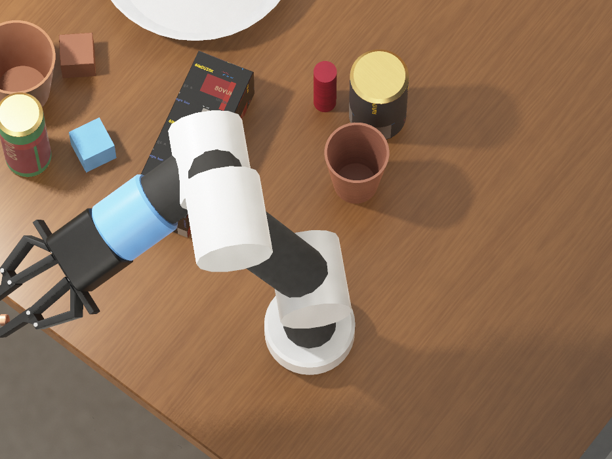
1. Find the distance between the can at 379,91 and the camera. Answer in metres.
approximately 3.68 meters
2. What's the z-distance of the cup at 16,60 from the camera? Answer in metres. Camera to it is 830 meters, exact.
It looks closer to 3.81 meters, so I'd double-check that 830 meters.
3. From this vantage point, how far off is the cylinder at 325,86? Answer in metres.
approximately 3.73 meters
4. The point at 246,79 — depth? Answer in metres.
approximately 3.74 meters
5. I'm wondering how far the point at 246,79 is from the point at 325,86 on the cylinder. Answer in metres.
approximately 0.09 meters
